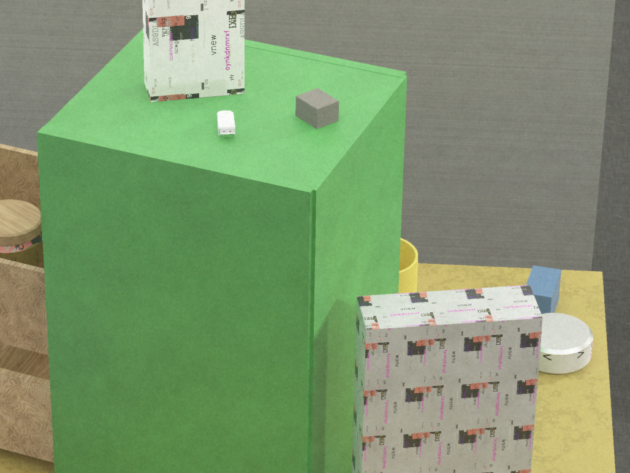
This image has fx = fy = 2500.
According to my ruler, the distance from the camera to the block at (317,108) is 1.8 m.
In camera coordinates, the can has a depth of 2.1 m.
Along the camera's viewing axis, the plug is 1.8 m out.
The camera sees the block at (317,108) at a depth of 1.8 m.
